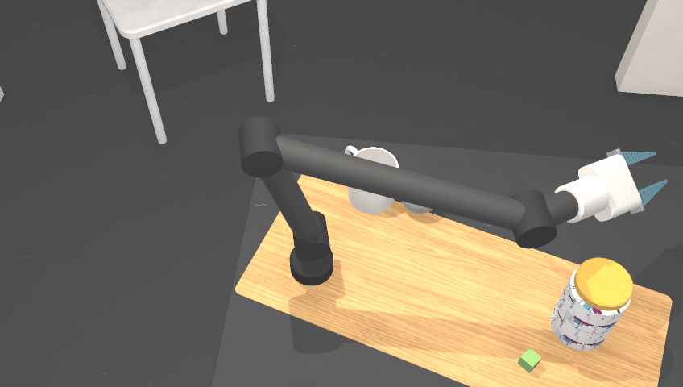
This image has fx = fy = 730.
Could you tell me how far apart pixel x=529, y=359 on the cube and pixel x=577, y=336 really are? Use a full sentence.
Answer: As the crow flies, pixel x=529, y=359 on the cube to pixel x=577, y=336 is 3.1in.
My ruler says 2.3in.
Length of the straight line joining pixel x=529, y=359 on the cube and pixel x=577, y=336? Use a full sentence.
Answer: As the crow flies, pixel x=529, y=359 on the cube to pixel x=577, y=336 is 2.3in.
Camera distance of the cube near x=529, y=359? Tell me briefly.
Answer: The scene depth at the cube near x=529, y=359 is 31.4in.
